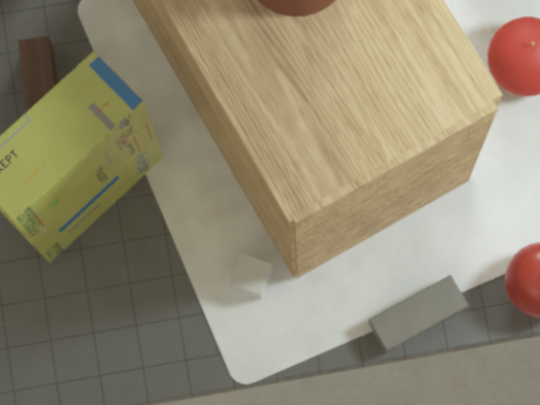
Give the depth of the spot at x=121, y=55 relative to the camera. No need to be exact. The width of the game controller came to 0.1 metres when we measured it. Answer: It's about 1.8 metres away.
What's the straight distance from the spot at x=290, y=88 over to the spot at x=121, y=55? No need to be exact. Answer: I get 0.4 metres.
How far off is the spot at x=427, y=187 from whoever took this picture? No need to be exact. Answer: It's 1.6 metres away.
